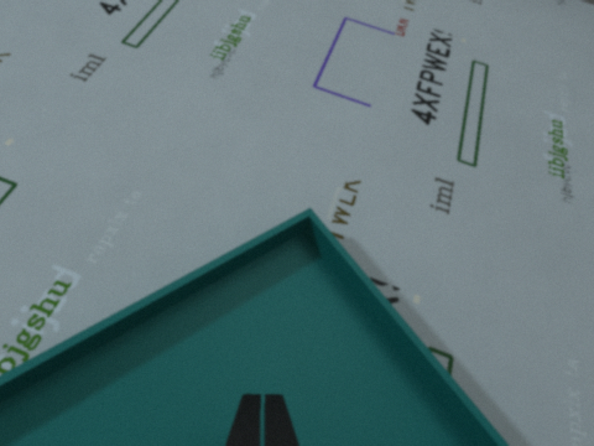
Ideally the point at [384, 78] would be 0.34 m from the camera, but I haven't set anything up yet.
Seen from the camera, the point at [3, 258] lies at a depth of 0.17 m.
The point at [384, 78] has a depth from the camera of 0.27 m.
